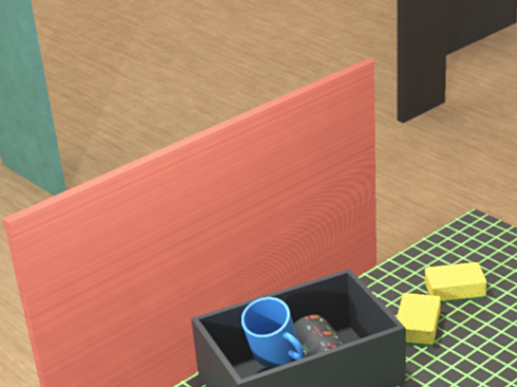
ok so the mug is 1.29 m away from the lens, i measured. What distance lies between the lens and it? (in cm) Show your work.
Distance = 129.0 cm (given)
So the depth is 129.0 cm.
